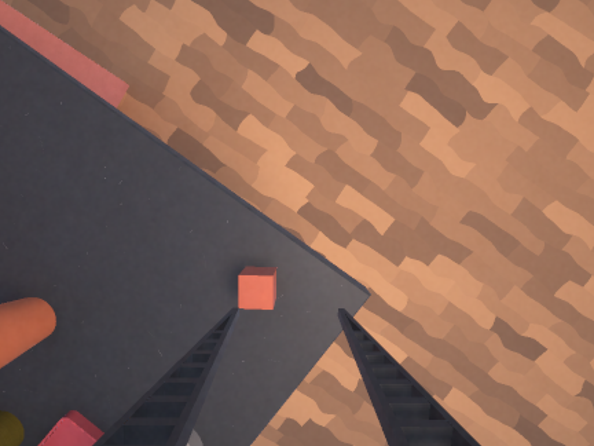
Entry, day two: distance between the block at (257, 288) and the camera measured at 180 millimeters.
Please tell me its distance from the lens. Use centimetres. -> No need to estimate: it's 18 cm.
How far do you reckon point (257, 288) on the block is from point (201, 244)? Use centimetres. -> 5.9 cm
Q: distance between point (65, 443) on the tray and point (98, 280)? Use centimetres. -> I get 15.2 cm.
